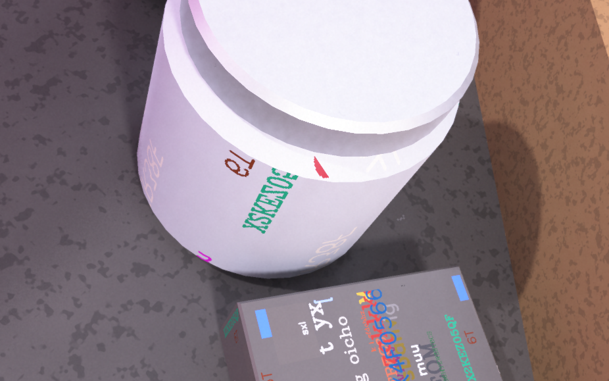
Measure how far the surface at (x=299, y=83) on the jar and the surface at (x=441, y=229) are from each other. 0.127 m
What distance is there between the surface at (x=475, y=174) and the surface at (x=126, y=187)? 0.139 m
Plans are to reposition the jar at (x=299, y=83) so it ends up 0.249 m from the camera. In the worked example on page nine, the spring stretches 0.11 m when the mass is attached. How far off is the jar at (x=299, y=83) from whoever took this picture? 0.177 m
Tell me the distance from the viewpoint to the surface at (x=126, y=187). 0.255 m
